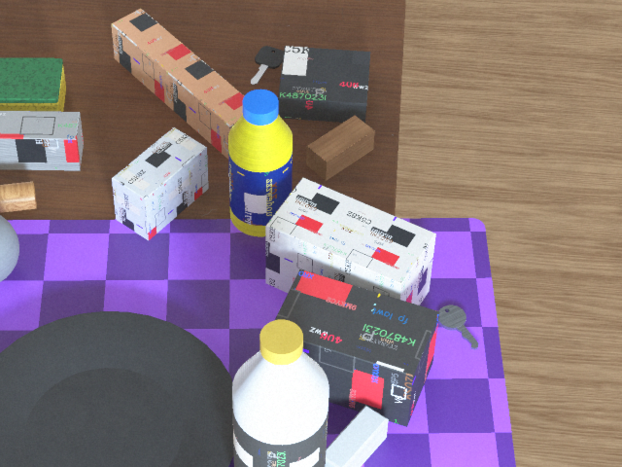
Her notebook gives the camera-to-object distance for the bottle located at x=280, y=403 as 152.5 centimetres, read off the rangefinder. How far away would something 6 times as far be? 915 centimetres
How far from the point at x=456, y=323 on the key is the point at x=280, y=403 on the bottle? Approximately 39.2 centimetres
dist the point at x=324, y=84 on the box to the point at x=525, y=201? Approximately 150.4 centimetres
